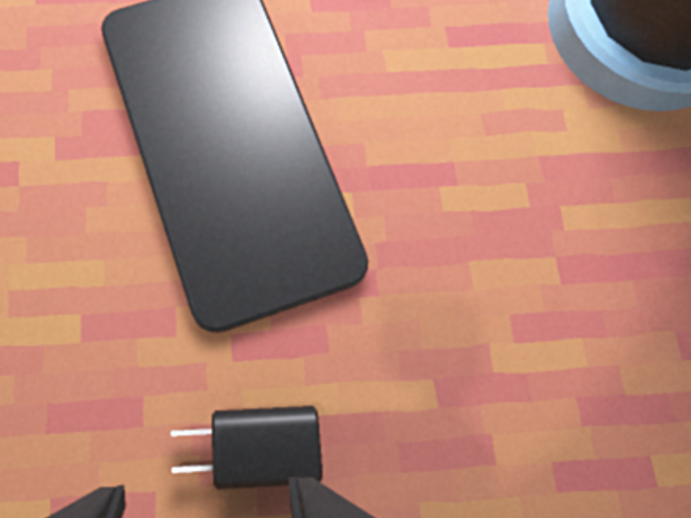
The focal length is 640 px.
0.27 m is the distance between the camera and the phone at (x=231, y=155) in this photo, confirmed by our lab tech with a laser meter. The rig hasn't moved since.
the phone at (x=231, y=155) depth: 0.27 m
